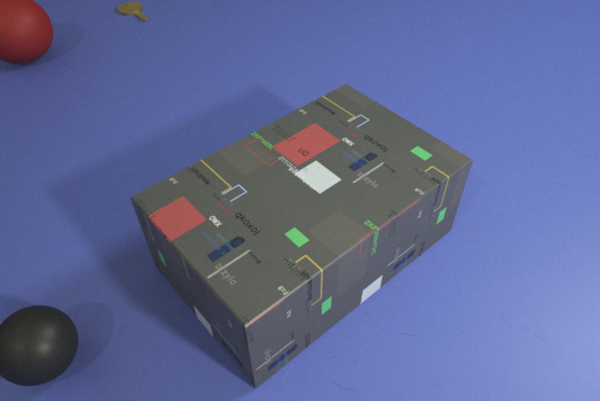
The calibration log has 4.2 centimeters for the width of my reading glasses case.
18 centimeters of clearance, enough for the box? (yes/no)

yes

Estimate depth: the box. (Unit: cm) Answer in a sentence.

The box has a depth from the camera of 25.4 centimeters.

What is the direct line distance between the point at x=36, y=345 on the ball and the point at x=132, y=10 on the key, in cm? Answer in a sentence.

In the real scene, the point at x=36, y=345 on the ball and the point at x=132, y=10 on the key are separated by 41.9 centimeters, point to point.

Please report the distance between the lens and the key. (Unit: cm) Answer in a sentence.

The camera sees the key at a depth of 55 centimeters.

